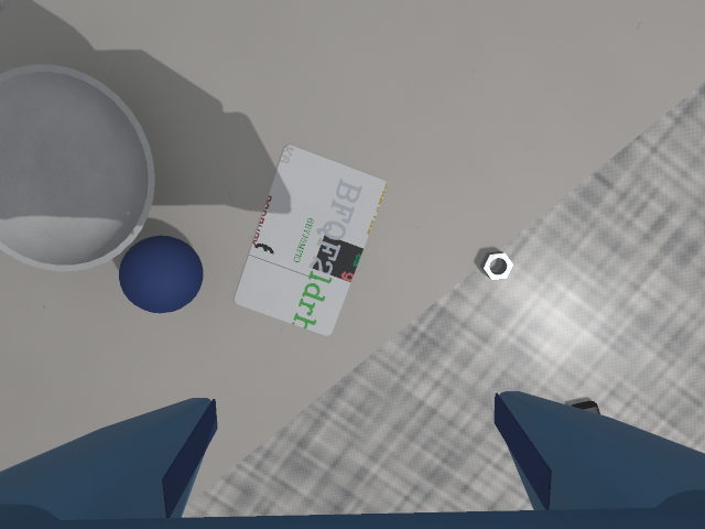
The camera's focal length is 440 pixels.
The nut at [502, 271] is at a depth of 0.223 m.
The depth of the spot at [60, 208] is 0.221 m.
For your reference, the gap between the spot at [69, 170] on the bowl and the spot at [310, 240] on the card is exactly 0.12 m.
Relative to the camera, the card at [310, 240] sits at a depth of 0.222 m.
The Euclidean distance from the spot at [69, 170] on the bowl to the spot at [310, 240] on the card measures 0.12 m.
